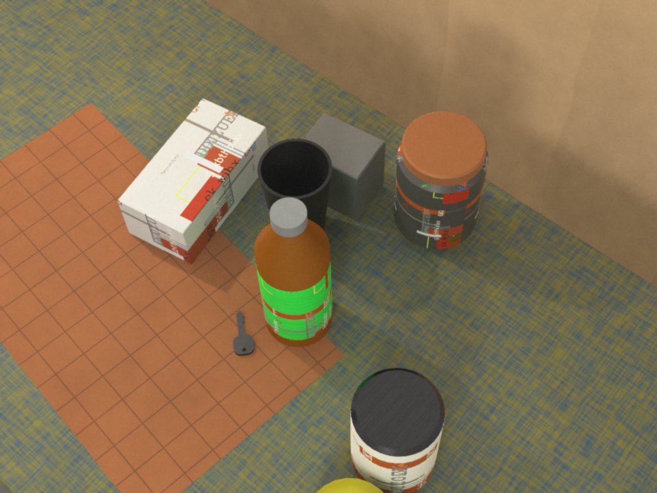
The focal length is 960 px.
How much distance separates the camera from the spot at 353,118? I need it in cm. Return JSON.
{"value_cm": 104.8}
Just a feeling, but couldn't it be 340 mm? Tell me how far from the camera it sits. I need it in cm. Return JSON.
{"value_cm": 104.8}
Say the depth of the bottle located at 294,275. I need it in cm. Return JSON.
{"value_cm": 79.6}
